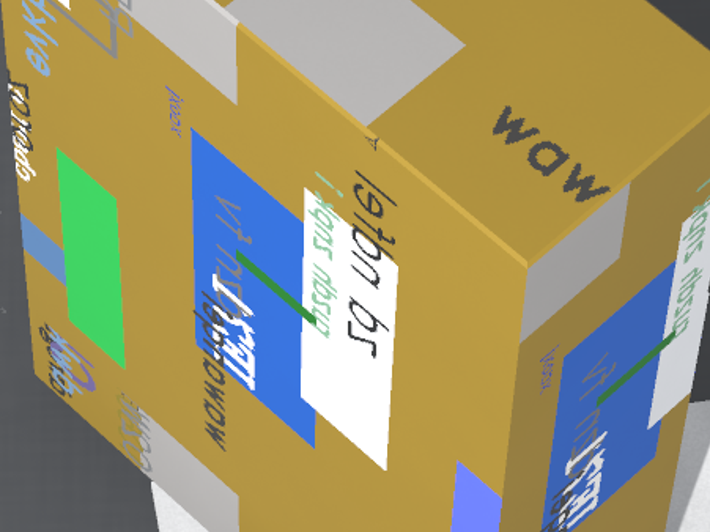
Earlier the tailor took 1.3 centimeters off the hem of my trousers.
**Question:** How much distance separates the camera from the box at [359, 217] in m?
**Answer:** It's about 0.751 meters away.

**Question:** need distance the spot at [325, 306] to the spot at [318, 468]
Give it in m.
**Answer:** I'd say 0.066 meters.

